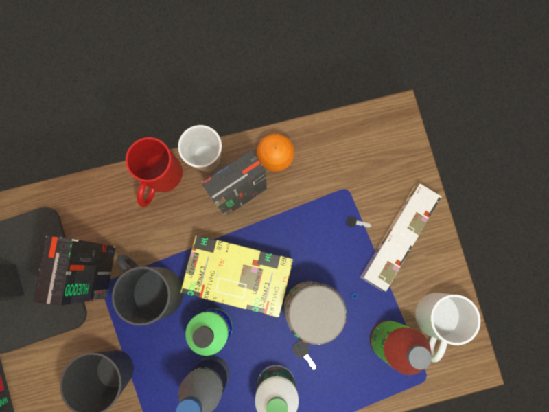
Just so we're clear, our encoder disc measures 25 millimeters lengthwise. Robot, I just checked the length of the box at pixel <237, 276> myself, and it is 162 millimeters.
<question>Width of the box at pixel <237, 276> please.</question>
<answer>roughly 94 millimeters</answer>
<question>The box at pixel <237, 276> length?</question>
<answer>162 millimeters</answer>
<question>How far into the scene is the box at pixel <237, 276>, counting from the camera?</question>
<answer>roughly 782 millimeters</answer>
